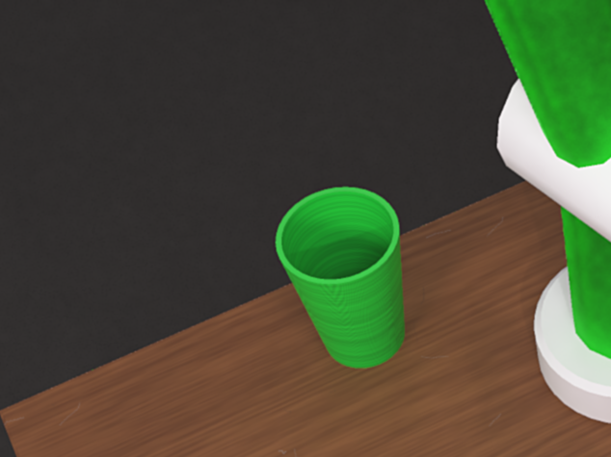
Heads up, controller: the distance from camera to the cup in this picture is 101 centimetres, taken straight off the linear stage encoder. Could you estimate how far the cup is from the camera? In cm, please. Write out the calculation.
Depth = 101.0 cm, as given
No estimate is needed, so the answer is 101.0 cm.
